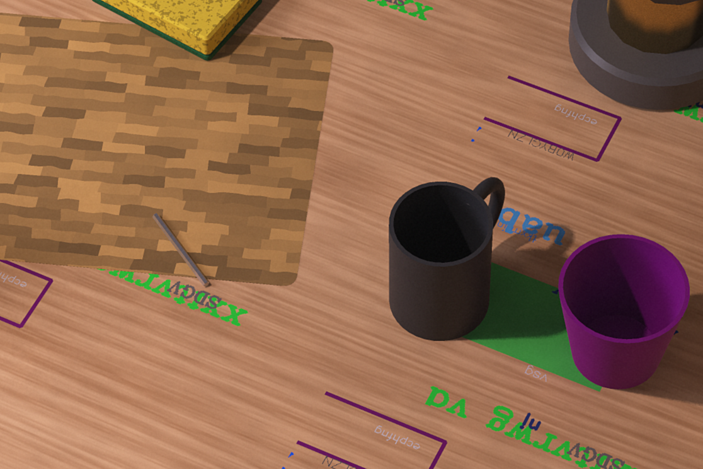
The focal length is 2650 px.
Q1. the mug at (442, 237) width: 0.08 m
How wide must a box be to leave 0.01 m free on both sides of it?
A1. 0.1 m

